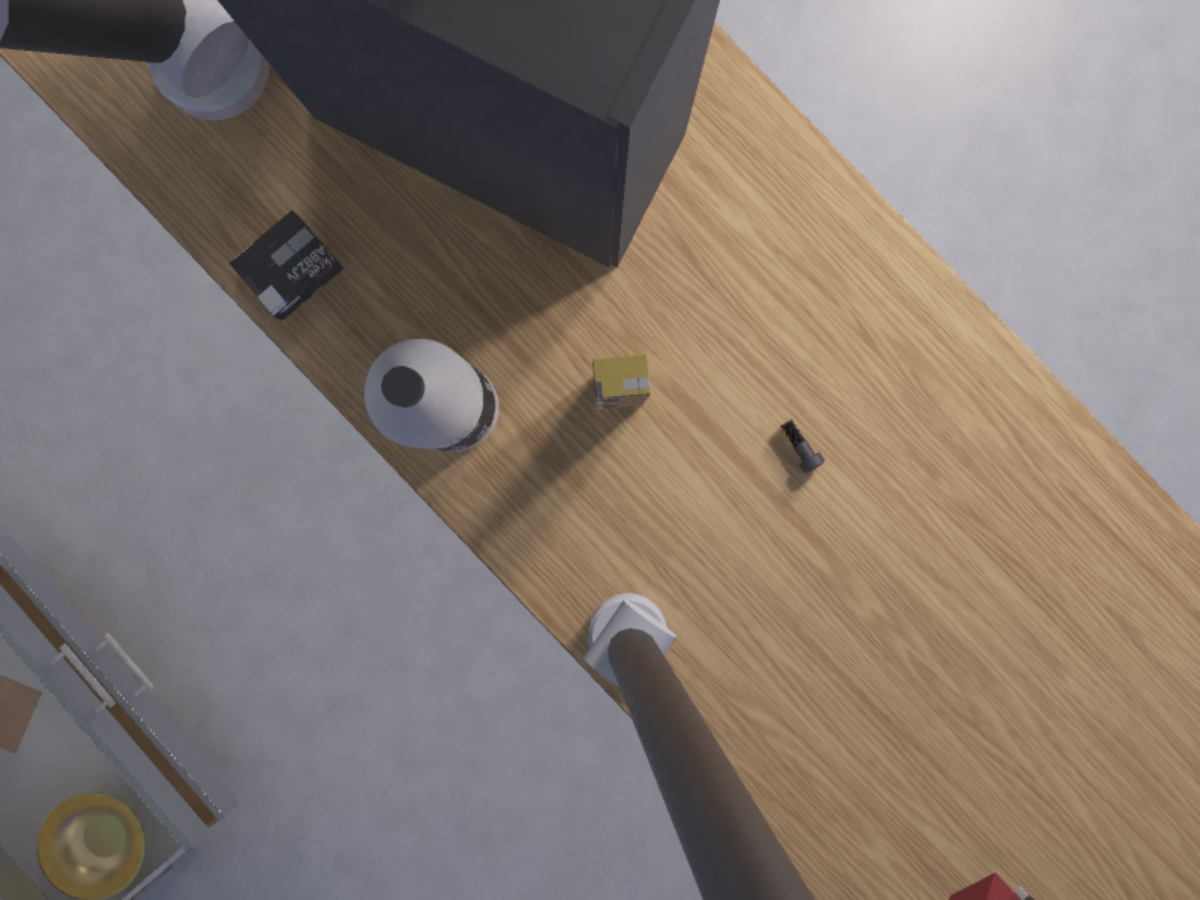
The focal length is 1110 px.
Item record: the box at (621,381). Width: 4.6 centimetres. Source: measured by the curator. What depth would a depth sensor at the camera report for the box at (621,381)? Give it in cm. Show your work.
True size = 4.6 cm (your figure)
Opposite edges: (594, 384), (648, 379)
Apparent size = √((648 − 594)² + (384 − 379)²) = 54 px
Depth = focal length × true size / apparent size = 1110 × 4.6 / 54 = 94.6 cm
